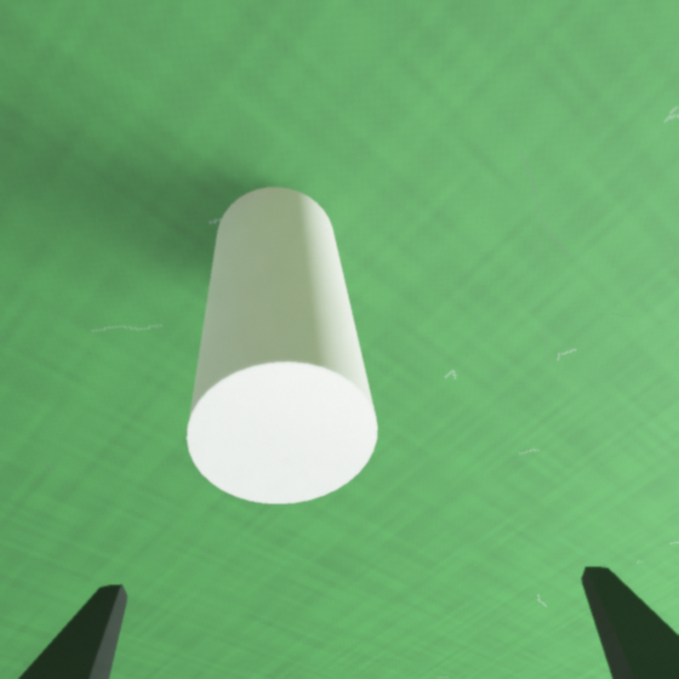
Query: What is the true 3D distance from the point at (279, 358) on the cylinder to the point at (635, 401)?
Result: about 146 mm
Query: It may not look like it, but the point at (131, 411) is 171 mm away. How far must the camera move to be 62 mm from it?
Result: 109 mm
